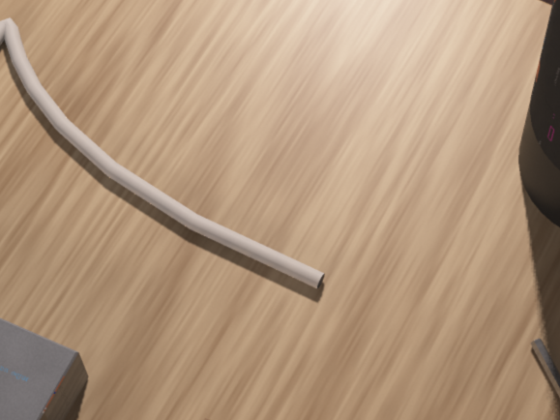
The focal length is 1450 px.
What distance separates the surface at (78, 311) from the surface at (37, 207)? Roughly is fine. ~5cm.
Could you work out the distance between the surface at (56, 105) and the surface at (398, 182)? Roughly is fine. ~15cm.
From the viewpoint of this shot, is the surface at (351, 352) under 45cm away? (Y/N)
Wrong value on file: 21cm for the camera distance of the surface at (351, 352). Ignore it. N.
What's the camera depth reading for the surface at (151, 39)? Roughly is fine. ~64cm.
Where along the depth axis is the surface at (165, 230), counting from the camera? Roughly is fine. ~59cm.
